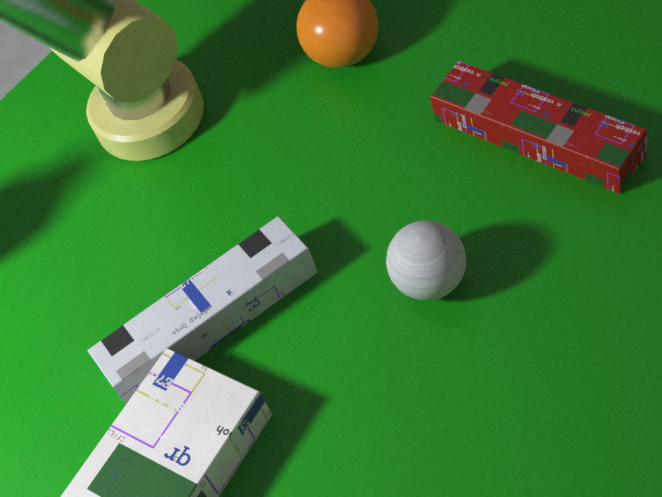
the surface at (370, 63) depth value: 1.119 meters
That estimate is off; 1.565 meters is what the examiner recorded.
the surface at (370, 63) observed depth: 1.565 meters
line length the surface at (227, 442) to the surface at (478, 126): 0.491 meters
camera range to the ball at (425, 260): 1.275 meters
